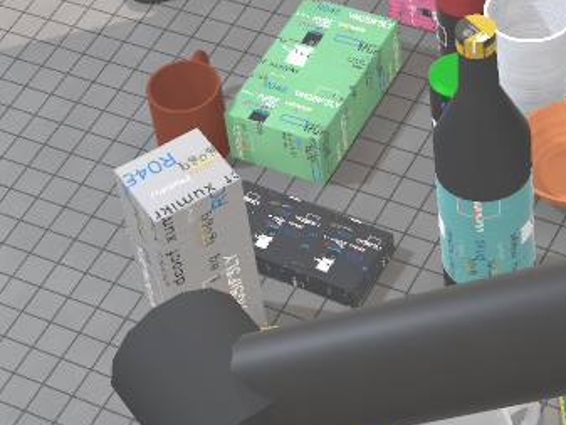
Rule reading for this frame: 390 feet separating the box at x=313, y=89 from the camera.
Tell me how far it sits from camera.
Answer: That 390 feet doesn't fit this picture. I'd estimate 6 feet.
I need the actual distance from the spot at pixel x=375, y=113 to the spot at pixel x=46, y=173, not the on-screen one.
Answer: 1 foot.
